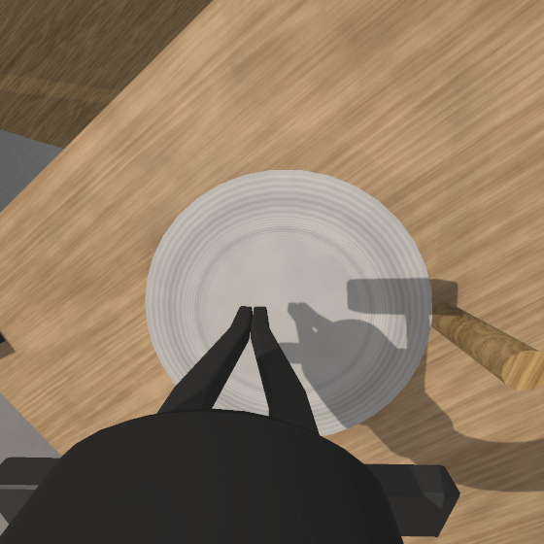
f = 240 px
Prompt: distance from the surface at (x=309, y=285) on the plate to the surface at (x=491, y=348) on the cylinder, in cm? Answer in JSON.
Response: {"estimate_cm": 11.3}

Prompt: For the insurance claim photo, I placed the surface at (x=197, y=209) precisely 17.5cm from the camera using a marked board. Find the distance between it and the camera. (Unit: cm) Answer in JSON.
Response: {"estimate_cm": 17.5}

